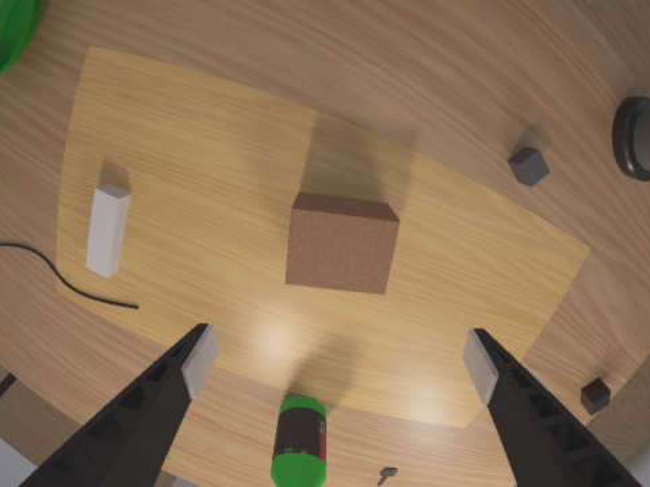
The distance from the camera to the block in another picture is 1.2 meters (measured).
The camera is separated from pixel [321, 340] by 0.31 meters.
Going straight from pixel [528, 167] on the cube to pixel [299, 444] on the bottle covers 0.32 meters.
